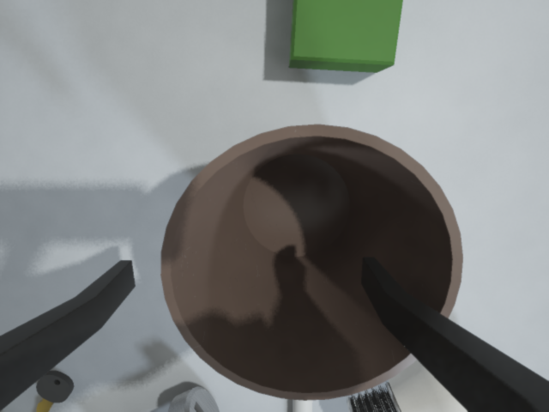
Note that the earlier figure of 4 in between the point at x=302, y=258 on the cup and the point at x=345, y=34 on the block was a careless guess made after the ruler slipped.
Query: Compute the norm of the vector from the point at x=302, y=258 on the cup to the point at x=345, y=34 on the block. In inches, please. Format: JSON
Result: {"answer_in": 4.2}
